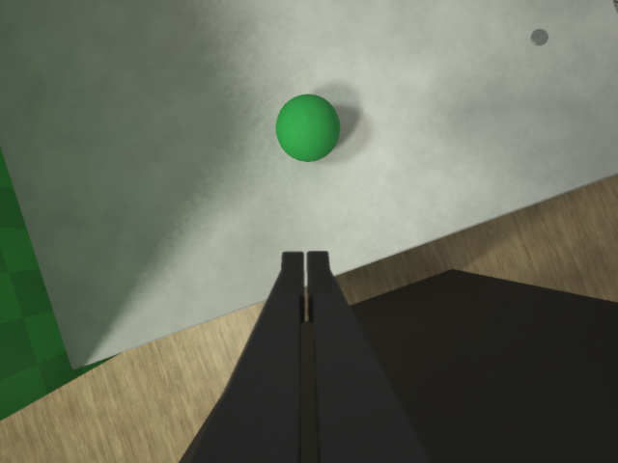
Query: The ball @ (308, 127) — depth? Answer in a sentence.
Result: The z-distance from the camera to the ball @ (308, 127) is 0.287 metres.
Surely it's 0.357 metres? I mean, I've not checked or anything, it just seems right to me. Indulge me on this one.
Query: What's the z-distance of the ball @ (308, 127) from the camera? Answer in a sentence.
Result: The distance from the camera to the ball @ (308, 127) is 0.287 metres.
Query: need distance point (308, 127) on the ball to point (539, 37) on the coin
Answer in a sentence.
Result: Between point (308, 127) on the ball and point (539, 37) on the coin, the distance is 0.293 metres.
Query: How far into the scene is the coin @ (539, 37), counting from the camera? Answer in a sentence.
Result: The distance from the camera to the coin @ (539, 37) is 0.346 metres.
